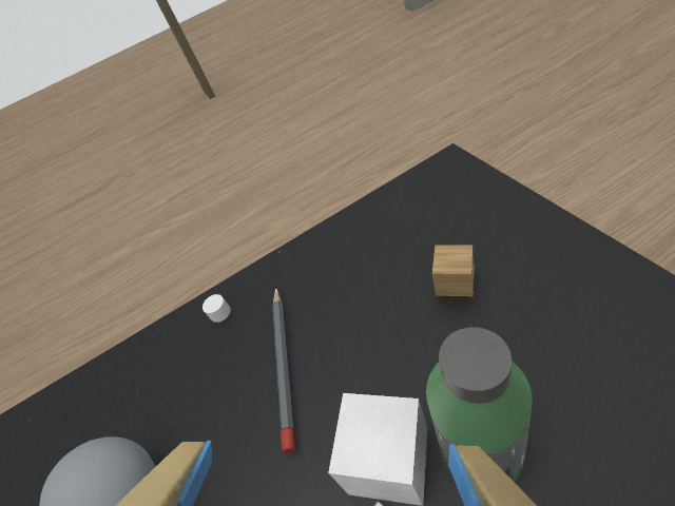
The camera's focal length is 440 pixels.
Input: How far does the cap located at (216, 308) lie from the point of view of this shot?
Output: 0.39 m
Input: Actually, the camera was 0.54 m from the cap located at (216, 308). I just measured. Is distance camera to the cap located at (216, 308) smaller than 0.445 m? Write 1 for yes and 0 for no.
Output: 0
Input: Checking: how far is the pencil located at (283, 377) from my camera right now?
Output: 0.463 m
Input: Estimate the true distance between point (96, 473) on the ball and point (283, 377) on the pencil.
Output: 0.18 m
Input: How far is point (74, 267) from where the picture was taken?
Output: 2.759 m
